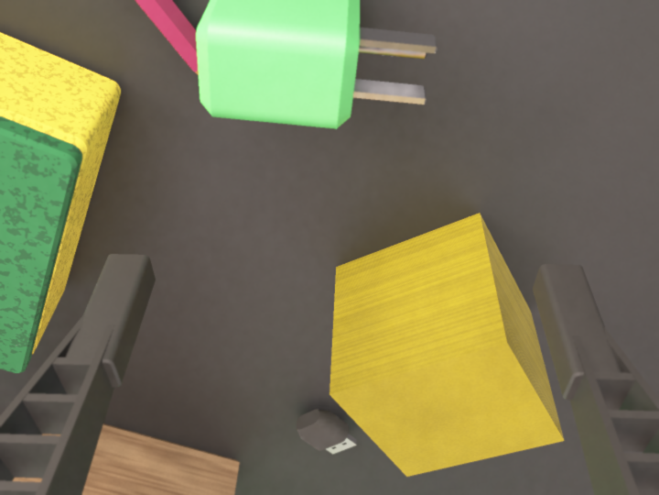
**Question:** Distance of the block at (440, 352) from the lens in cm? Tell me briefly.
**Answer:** Roughly 17.2 centimetres.

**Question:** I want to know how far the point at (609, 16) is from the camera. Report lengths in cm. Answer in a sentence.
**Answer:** It's roughly 15.8 centimetres from the lens.

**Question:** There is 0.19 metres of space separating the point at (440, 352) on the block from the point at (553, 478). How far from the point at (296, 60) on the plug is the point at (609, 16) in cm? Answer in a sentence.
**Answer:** I get 8.7 centimetres.

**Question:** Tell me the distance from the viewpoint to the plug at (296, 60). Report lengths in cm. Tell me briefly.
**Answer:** 13.3 centimetres.

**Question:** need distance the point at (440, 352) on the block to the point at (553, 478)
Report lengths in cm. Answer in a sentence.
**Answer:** It's 19 centimetres.

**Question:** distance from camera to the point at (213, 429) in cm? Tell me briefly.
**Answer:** 30.4 centimetres.

